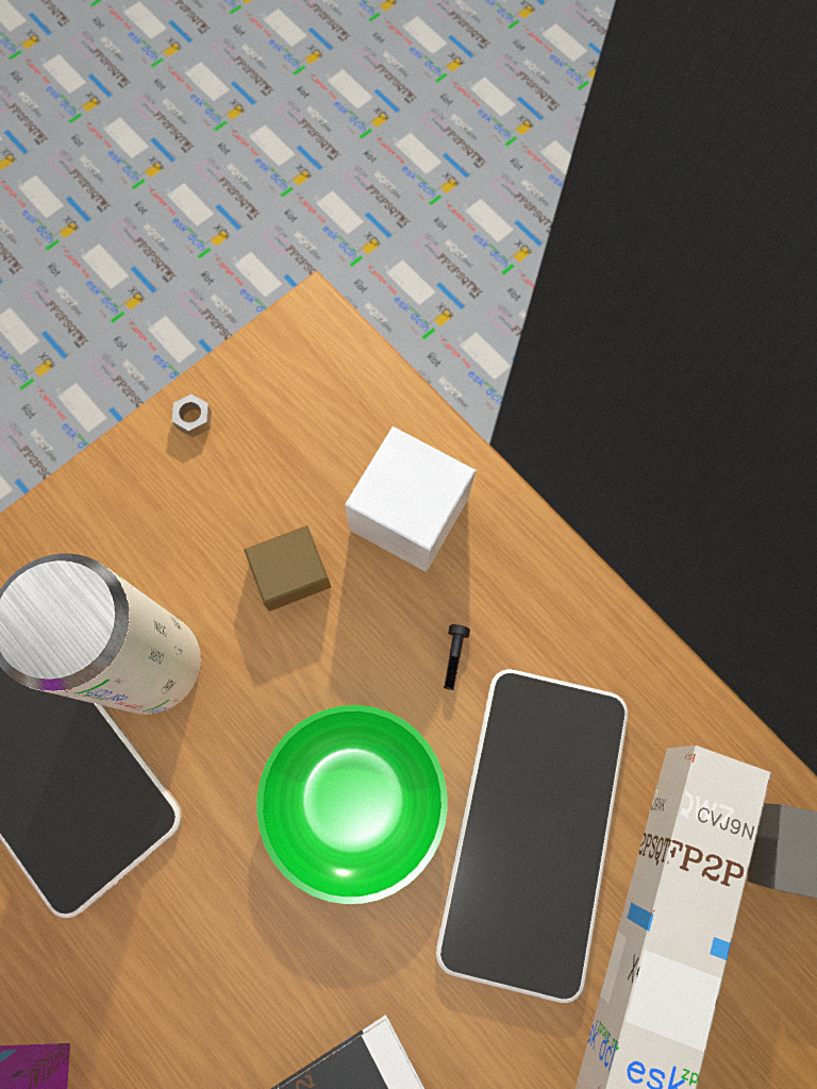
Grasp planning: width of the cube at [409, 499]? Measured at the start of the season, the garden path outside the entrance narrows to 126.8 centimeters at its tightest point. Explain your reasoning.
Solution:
Distance from the camera ~ 43.3 cm
Edge pixels: (364, 473), (454, 523)
Size in the image = sqrt((454 - 364)**2 + (523 - 473)**2) = 103 px
Focal length ~ 860 px
True size = distance from the camera * size in the image / focal length = 43.3 * 103 / 860 = 5.2 cm
